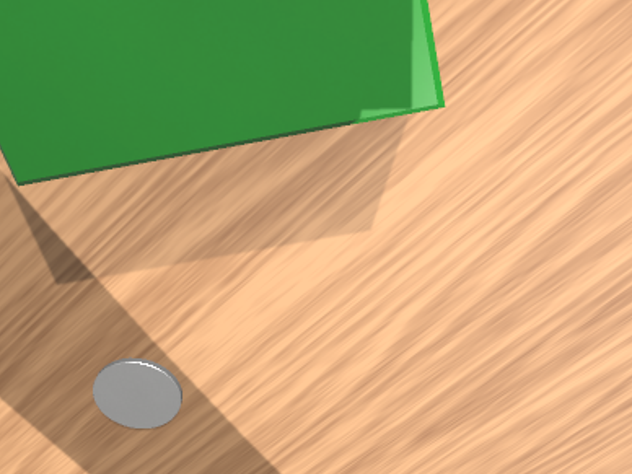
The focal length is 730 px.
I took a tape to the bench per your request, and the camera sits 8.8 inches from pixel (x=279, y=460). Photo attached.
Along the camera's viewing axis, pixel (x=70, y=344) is 8.1 inches out.
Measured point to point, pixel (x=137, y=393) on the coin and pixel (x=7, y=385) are 1.4 inches apart.
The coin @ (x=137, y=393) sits 8.3 inches from the camera.
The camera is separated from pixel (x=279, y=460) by 8.8 inches.
